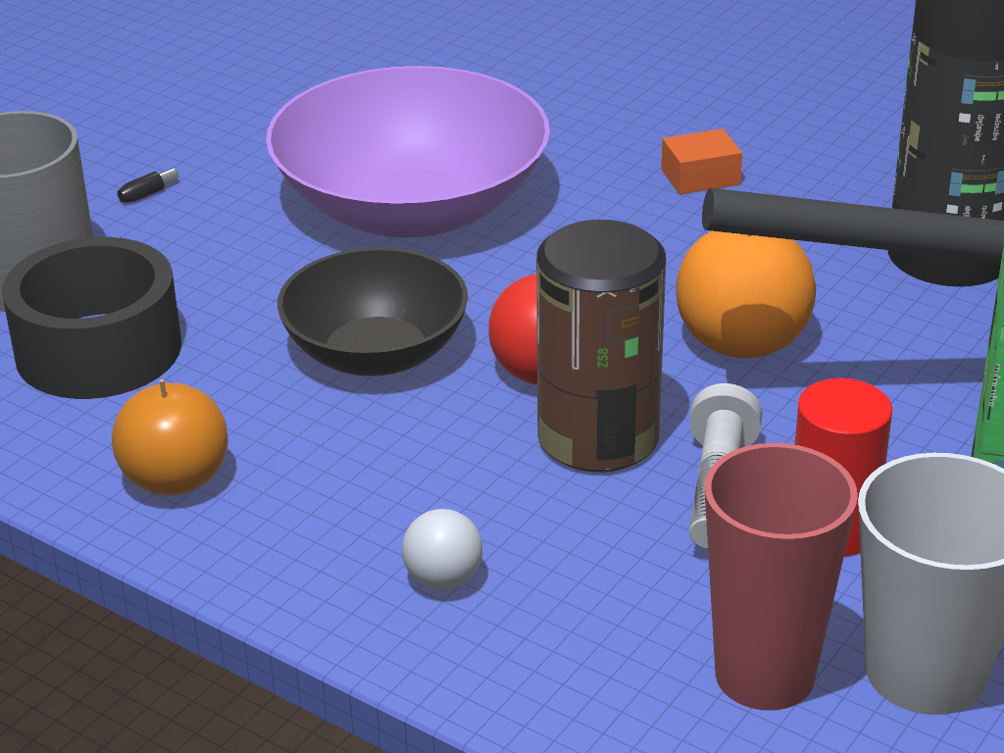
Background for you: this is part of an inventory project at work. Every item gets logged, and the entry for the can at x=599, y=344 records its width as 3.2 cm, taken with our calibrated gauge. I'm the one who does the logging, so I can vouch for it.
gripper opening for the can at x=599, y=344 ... 3.2 cm
